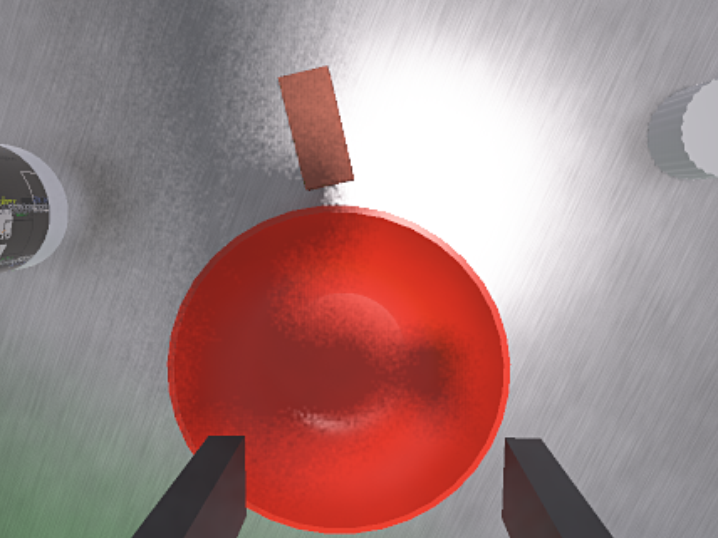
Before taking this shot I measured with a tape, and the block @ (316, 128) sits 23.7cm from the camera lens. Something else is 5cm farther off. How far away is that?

That comes to 28.7cm.

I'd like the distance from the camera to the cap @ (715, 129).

The depth is 22.1cm.

